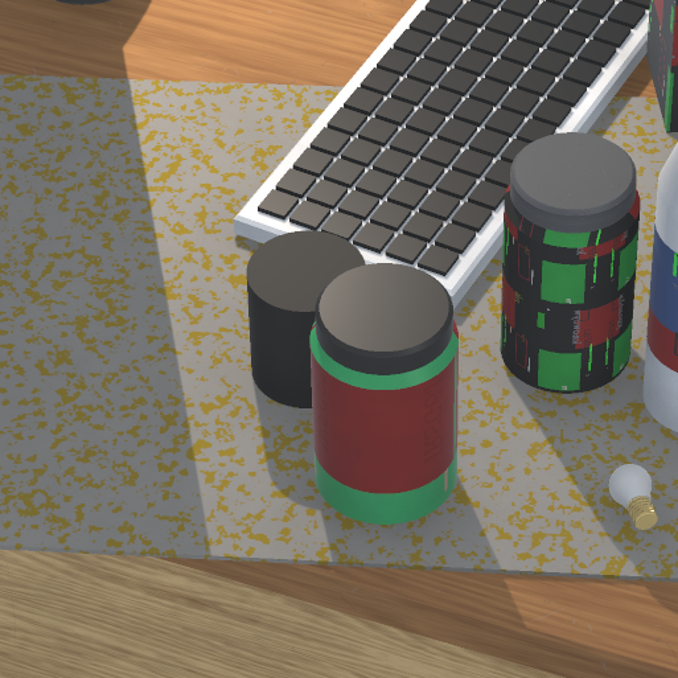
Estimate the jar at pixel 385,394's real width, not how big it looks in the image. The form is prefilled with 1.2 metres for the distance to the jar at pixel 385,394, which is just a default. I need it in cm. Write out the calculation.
Distance from the camera ≈ 152.2 cm
Opposite edges: (312, 393), (457, 393)
Apparent span = 457 - 312 = 145 px
Focal length ≈ 3240 px
Physical span = distance from the camera * apparent span / focal length = 152.2 * 145 / 3240 = 6.8 cm
